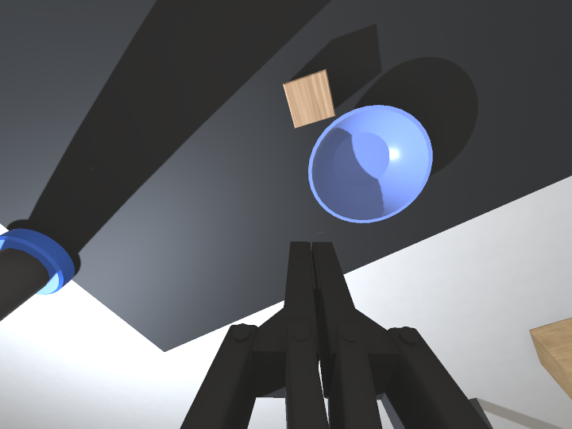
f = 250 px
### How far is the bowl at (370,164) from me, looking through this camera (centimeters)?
23.2 cm

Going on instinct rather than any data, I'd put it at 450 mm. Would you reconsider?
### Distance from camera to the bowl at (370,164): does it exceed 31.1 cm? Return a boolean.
false

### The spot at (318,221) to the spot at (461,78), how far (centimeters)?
17.2 cm

